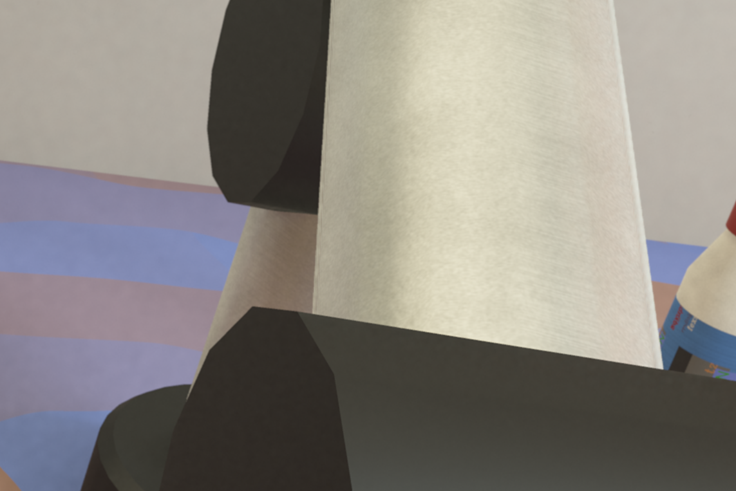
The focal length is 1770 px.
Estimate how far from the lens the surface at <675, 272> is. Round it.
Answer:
Approximately 1.01 m.
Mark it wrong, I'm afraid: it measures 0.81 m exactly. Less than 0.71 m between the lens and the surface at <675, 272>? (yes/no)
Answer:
no
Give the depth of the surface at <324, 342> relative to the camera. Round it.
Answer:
0.21 m from the camera.
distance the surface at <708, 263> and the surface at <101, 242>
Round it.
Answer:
It comes to 0.21 m.
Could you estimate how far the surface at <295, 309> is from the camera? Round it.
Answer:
That's 0.42 m.
